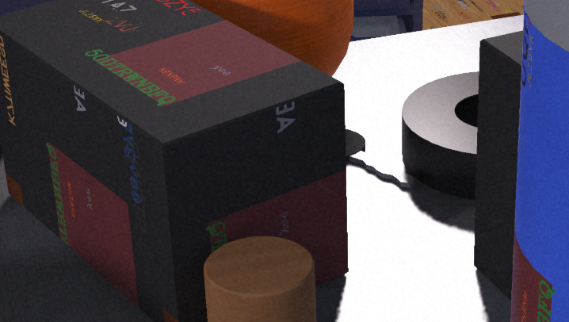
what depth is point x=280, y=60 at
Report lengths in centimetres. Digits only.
45.5

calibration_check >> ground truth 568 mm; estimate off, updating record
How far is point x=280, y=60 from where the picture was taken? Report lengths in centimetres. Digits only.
56.8

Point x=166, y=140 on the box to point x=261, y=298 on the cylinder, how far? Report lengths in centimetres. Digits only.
6.6

